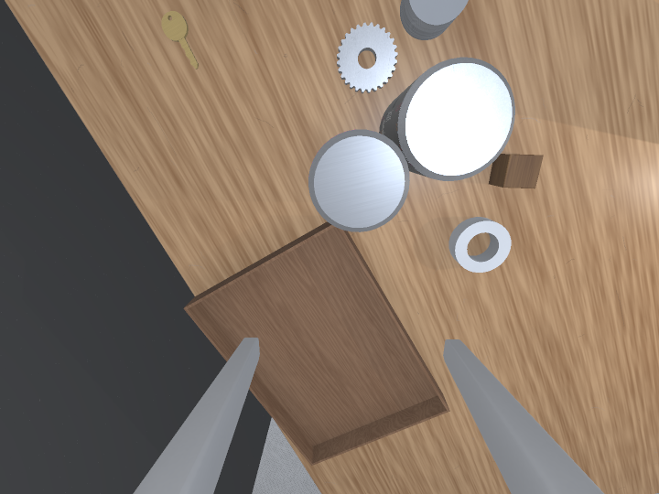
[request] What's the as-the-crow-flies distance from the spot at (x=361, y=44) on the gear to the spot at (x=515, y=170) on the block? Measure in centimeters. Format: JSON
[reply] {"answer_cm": 18}
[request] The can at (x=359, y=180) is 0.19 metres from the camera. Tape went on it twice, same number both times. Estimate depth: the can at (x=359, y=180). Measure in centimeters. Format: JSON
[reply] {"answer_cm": 19}
